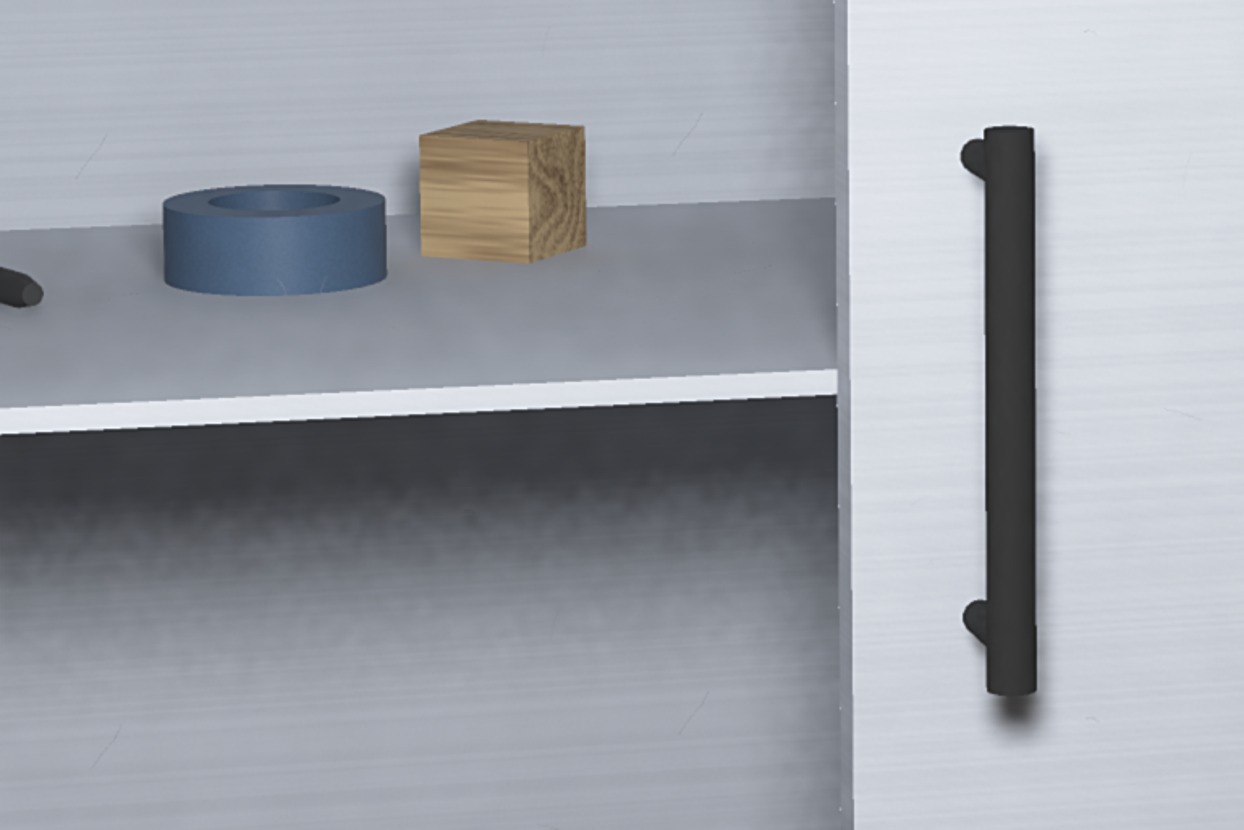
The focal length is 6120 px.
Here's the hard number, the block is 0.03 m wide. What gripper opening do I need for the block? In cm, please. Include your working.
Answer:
Physical size = 3.0 cm (from the question)
So the width is 3.0 cm.
